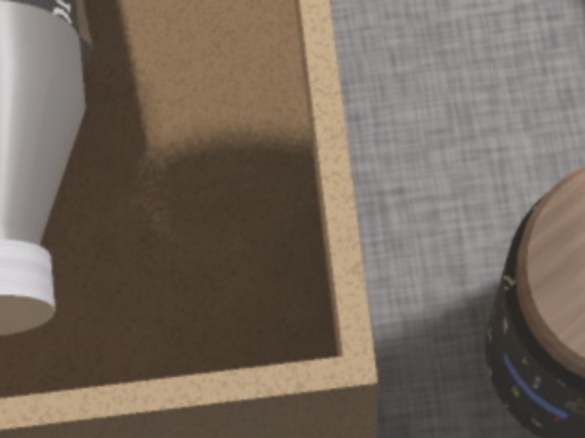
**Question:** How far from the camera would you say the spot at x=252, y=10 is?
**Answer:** 0.65 metres

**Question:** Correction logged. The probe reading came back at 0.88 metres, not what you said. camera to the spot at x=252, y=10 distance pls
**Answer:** 0.88 metres

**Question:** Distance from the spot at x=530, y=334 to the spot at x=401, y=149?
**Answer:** 0.18 metres

